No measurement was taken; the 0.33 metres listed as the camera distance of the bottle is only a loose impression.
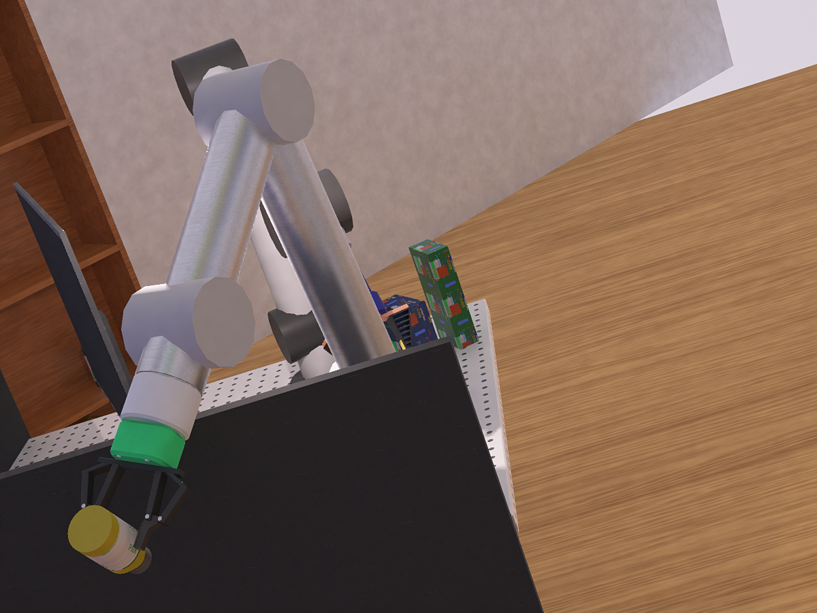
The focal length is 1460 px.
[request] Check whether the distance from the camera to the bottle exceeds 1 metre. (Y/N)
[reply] Y
